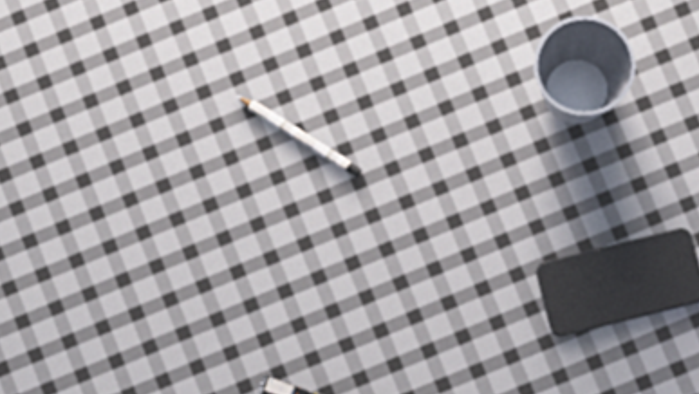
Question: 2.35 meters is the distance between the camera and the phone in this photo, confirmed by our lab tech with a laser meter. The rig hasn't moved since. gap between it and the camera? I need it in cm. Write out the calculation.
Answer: Distance from the camera ~ 235.0 cm (given)
No estimate is needed, so the answer is 235.0 cm.
